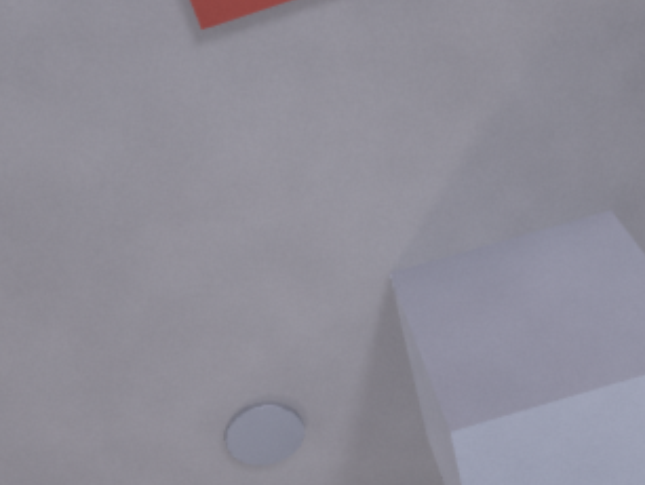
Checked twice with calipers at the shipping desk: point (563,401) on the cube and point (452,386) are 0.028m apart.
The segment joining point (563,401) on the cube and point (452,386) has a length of 0.028m.
